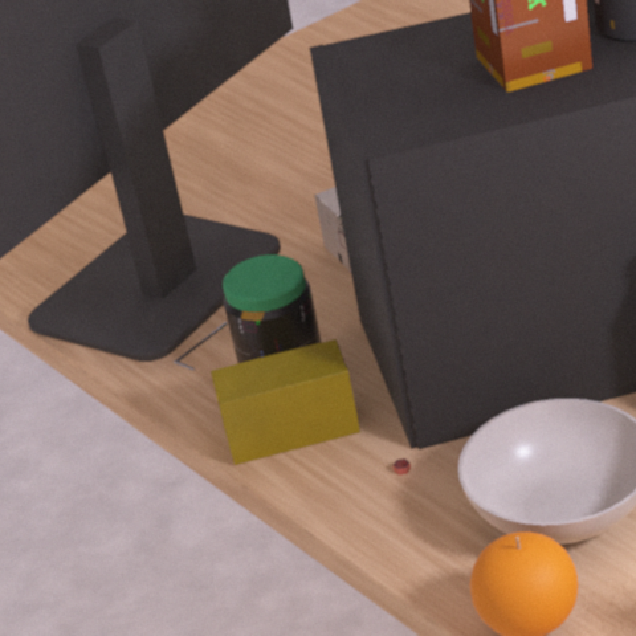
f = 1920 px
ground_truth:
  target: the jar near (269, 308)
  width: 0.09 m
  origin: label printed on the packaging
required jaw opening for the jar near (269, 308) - 0.09 m.
